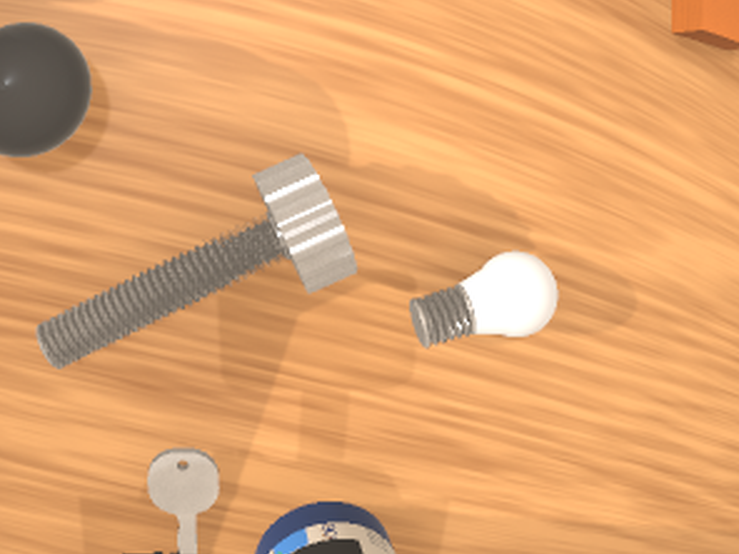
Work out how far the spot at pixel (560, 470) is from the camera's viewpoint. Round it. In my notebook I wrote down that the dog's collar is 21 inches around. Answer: 10 inches.
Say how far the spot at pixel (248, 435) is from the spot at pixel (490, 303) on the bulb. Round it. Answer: 4 inches.
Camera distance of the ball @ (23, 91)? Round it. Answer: 6 inches.
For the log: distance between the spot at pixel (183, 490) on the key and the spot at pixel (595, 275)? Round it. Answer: 7 inches.
